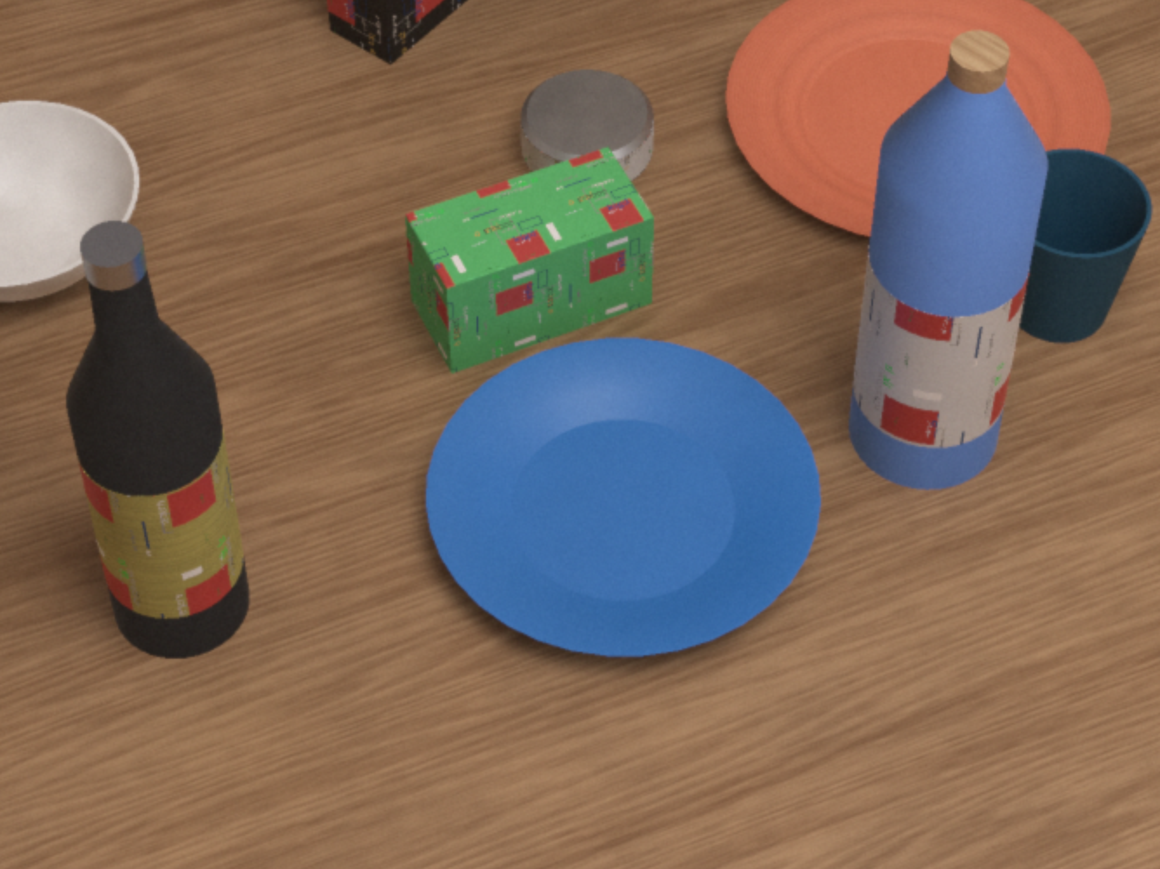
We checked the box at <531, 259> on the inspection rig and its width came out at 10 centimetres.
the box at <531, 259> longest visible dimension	16 centimetres.
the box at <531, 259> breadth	10 centimetres.
